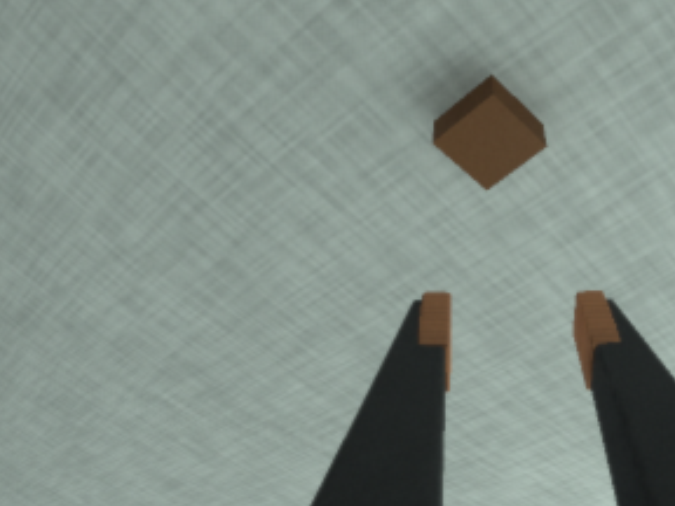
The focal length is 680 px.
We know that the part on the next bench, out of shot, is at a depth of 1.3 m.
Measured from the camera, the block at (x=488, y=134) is 0.22 m away.
